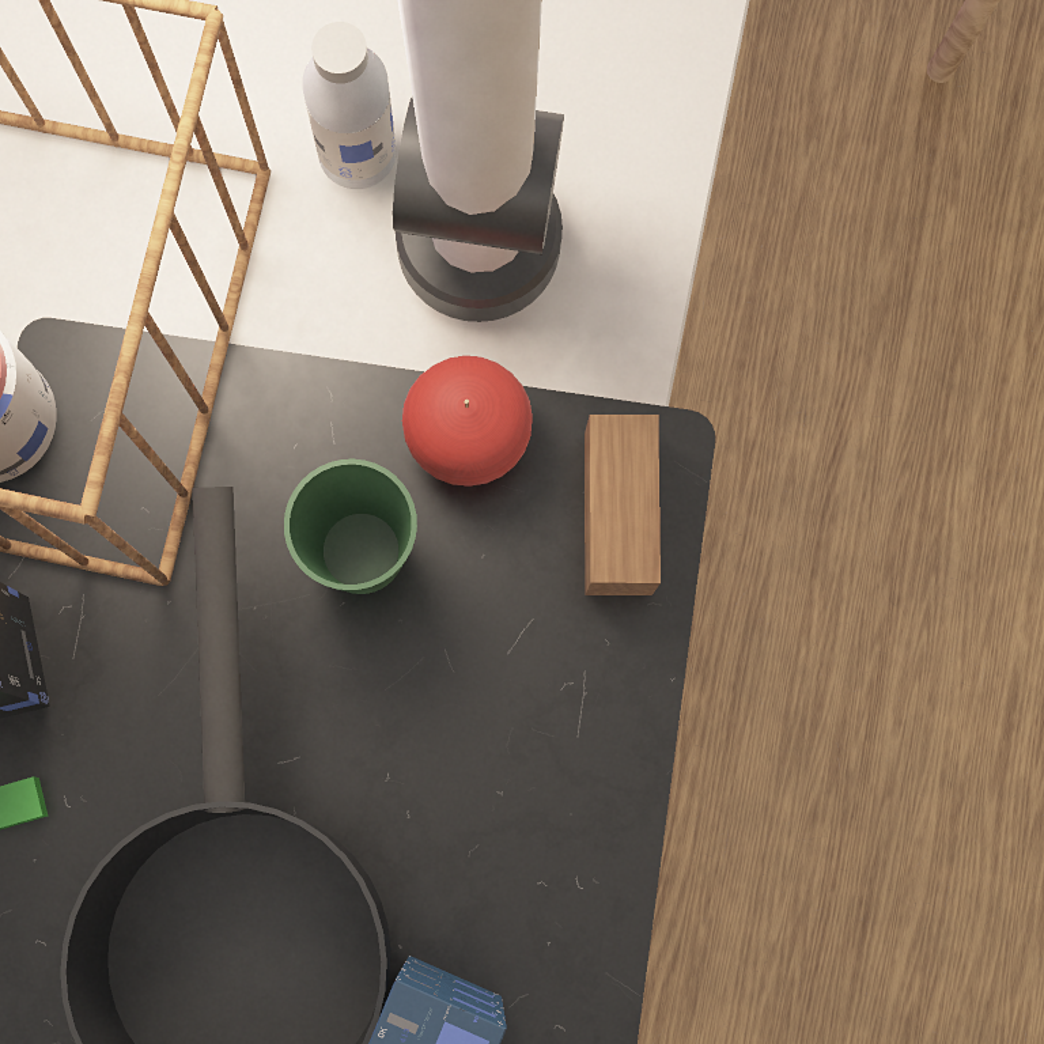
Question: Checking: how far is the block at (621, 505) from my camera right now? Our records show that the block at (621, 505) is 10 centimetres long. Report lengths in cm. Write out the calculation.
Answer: Actual size = 10.0 cm (from the question)
Edges: (622, 415), (622, 594)
Size in the image = 594 − 415 = 179 px
Focal length ≈ 1720 px
Distance from the camera = focal length × actual size ÷ size in the image = 1720 × 10.0 ÷ 179 = 96.1 cm
